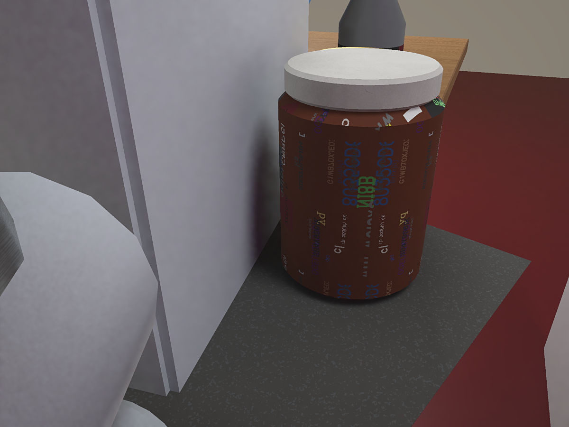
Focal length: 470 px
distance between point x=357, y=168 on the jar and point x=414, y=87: 0.044 meters
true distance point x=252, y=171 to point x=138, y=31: 0.133 meters
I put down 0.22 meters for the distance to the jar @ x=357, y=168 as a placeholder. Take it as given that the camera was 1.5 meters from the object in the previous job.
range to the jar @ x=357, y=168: 0.225 meters
